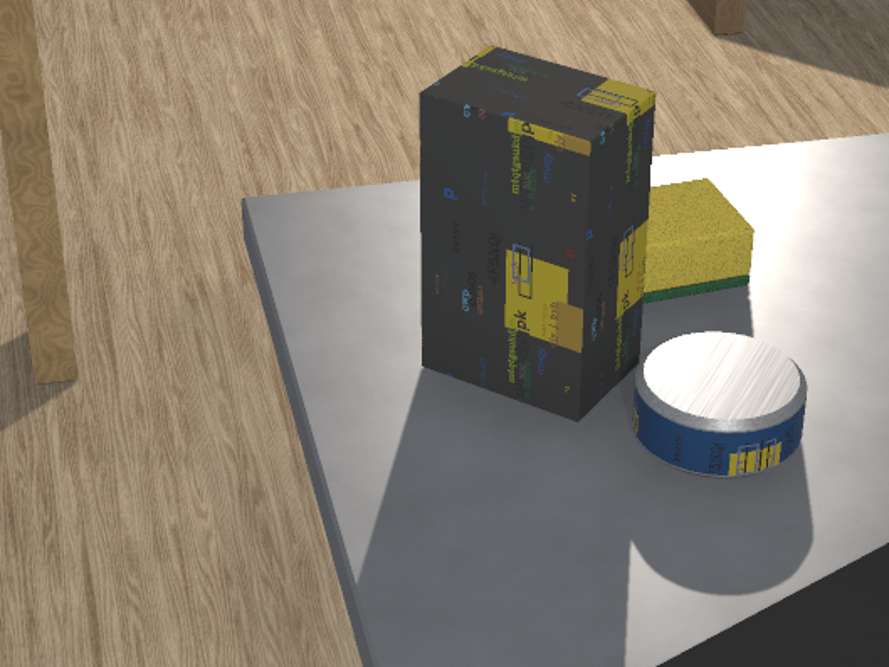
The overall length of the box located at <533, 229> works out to 17.2 centimeters.
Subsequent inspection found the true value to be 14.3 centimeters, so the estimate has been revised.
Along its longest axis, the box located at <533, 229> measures 14.3 centimeters.
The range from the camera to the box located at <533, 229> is 81.3 centimeters.
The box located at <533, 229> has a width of 9.3 centimeters.
